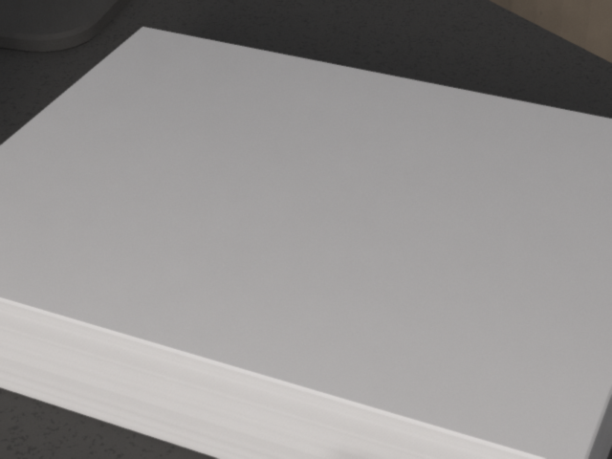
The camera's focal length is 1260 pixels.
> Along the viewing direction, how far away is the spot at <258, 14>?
About 0.645 m.
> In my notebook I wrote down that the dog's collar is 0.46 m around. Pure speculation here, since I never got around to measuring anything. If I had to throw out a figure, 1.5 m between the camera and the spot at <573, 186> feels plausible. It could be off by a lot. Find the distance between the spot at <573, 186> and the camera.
About 0.439 m.
